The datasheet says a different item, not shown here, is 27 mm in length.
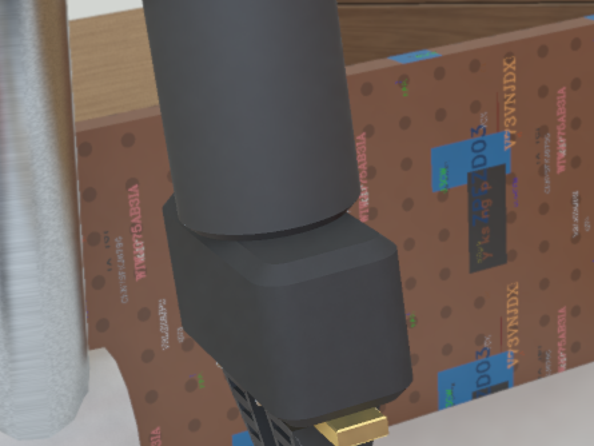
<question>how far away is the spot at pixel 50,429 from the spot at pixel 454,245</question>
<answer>386 mm</answer>
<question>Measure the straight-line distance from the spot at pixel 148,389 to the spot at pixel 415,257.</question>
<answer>208 mm</answer>
